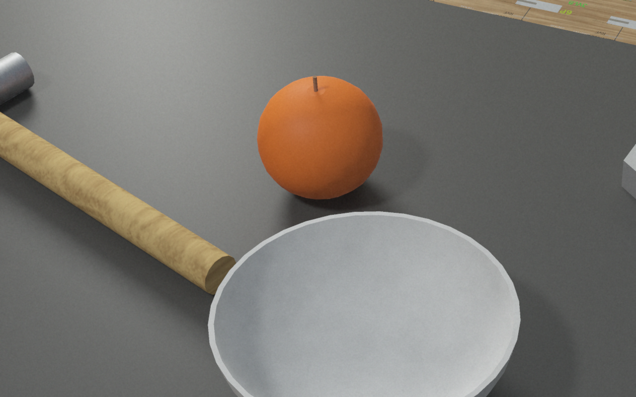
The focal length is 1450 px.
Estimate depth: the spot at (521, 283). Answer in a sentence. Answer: Its depth is about 0.824 m.
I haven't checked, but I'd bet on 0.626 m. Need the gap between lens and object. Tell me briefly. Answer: 0.824 m, roughly.
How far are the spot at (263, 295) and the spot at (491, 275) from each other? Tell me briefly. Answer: Around 0.125 m.
